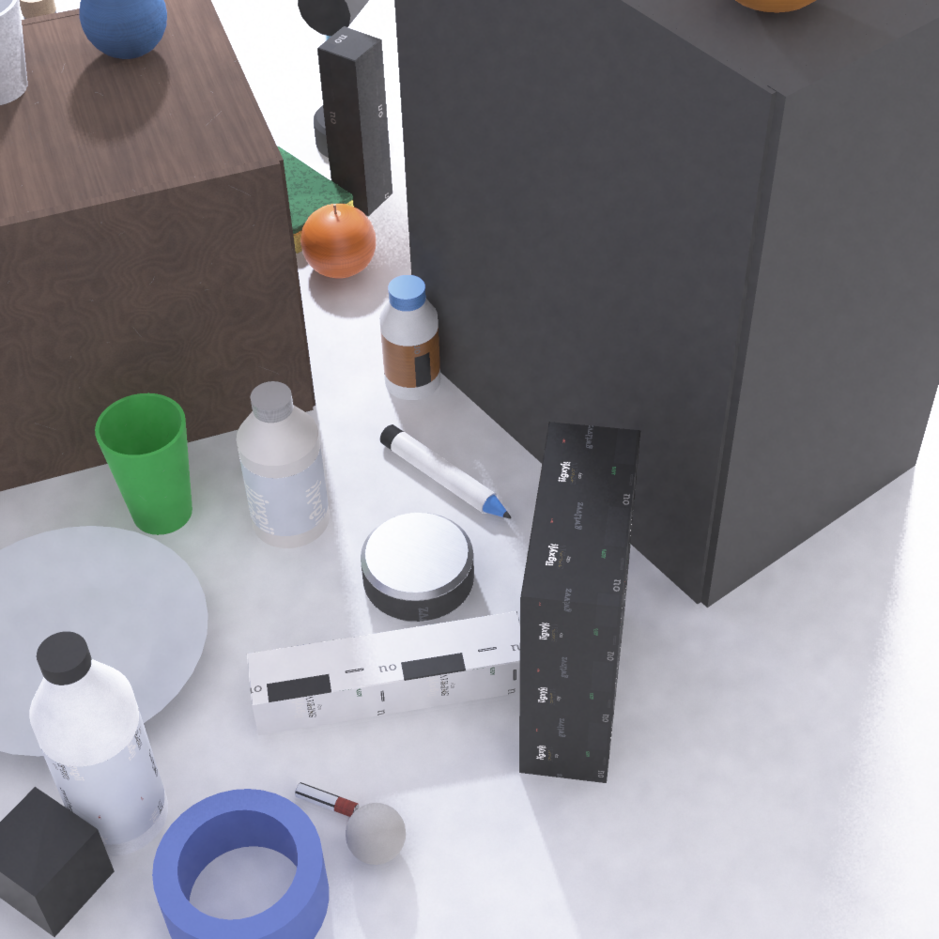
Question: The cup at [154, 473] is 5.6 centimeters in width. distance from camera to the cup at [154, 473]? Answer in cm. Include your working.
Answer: Real size ≈ 5.6 cm (from the question)
Endpoints: (115, 479), (187, 447)
Apparent size = √((187 − 115)² + (479 − 447)²) = 79 px
Focal length ≈ 1550 px
Depth = focal length × real size ÷ apparent size = 1550 × 5.6 ÷ 79 = 109.9 cm
